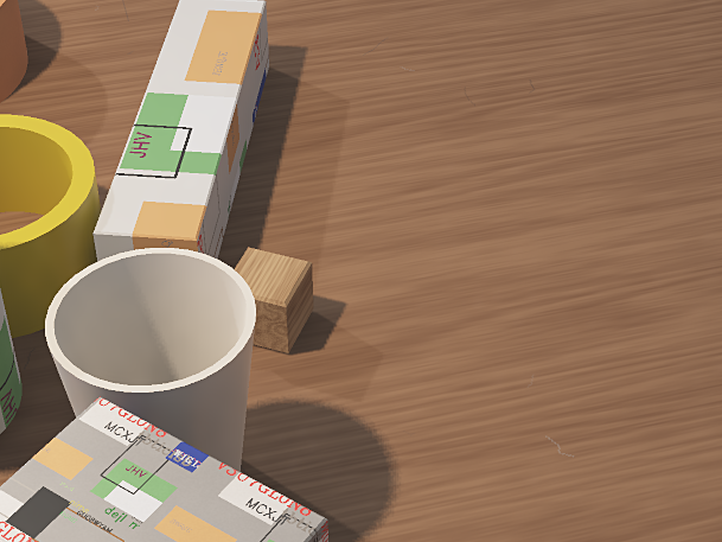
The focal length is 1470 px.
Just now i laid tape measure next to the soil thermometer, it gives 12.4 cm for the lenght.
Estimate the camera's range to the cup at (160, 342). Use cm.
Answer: 54.5 cm
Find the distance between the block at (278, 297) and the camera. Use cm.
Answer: 59.1 cm
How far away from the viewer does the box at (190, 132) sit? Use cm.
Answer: 65.5 cm
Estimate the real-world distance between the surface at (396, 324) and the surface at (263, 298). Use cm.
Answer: 6.2 cm
